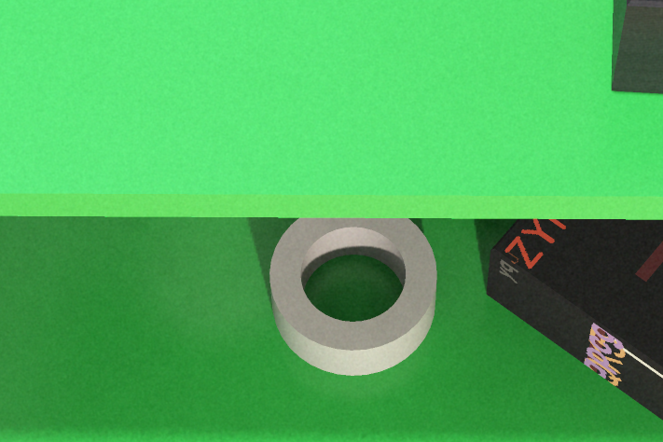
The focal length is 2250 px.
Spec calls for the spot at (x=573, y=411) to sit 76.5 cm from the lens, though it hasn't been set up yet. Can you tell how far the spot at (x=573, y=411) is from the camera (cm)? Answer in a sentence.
Seen from the camera, the spot at (x=573, y=411) lies at a depth of 68.3 cm.
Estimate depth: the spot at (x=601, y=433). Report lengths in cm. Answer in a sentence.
The z-distance from the camera to the spot at (x=601, y=433) is 68 cm.
